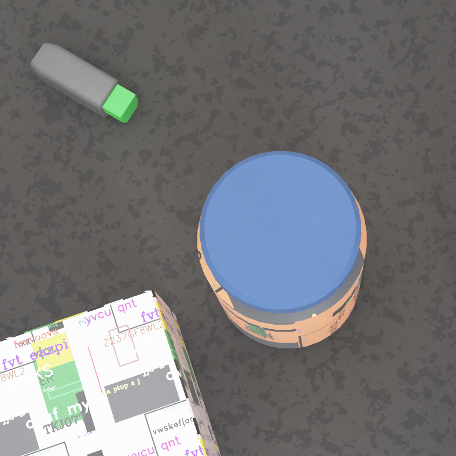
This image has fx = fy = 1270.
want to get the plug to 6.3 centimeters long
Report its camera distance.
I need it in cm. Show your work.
Actual size ≈ 5.1 cm
Opposite edges: (36, 54), (133, 112)
Size in the image = √((133 − 36)² + (112 − 54)²) = 113 px
Depth = focal length × actual size ÷ size in the image = 1270 × 5.1 ÷ 113 = 57.3 cm
